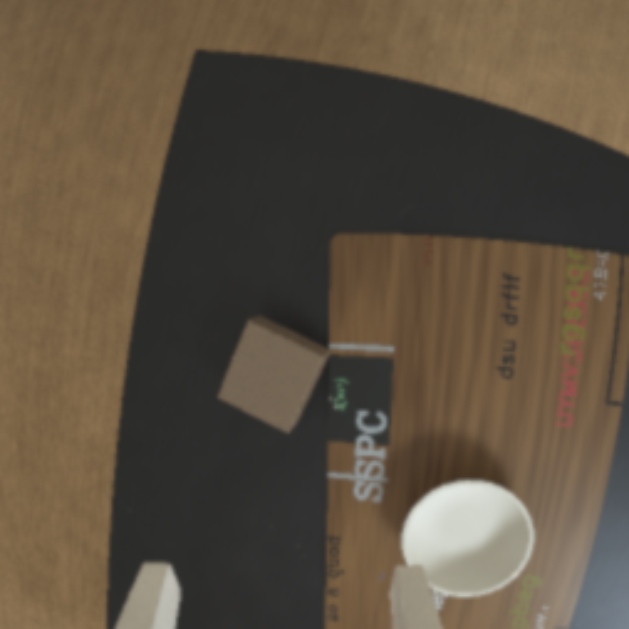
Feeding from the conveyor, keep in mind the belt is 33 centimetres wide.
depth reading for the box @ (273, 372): 37.7 centimetres
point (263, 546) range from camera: 42.9 centimetres
